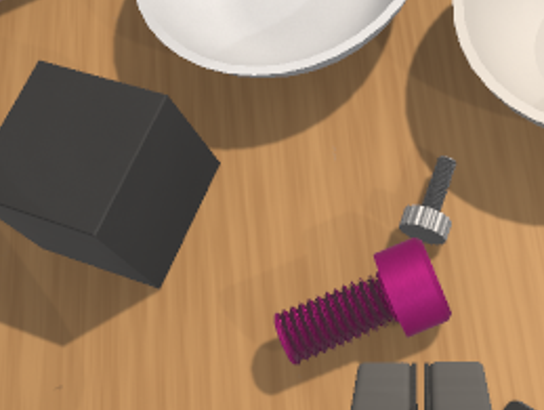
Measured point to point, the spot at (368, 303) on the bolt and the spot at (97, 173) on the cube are 8 cm apart.
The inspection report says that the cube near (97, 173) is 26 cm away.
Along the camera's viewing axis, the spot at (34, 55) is 34 cm out.
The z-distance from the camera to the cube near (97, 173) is 26 cm.
